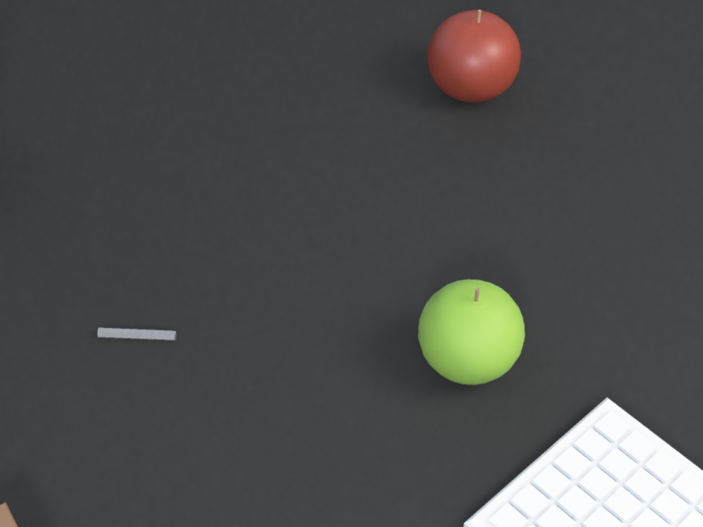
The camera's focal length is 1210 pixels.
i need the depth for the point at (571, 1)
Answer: About 41.4 inches.
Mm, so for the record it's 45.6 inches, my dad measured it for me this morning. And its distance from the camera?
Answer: 45.6 inches.
